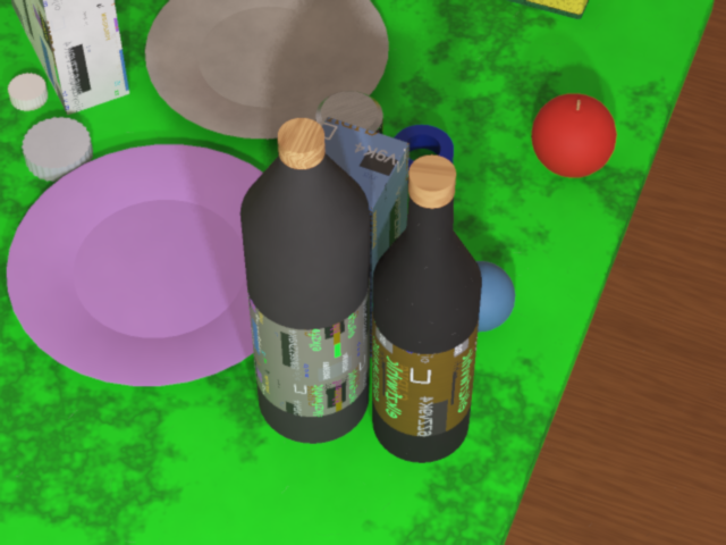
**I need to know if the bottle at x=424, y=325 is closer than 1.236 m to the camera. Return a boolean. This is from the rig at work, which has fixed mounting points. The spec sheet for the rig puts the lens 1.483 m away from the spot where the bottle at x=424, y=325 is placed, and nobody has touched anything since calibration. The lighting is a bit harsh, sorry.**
false

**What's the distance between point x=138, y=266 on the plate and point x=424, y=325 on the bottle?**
0.447 m

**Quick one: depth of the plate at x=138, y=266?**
1.815 m

